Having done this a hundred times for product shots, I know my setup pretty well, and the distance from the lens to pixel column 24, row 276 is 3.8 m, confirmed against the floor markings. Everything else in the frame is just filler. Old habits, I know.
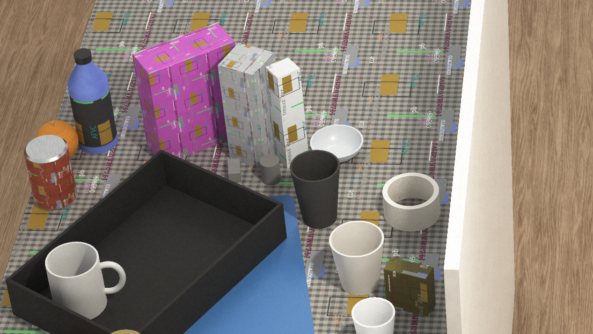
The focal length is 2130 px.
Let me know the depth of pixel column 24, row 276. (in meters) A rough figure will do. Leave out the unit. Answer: 3.8
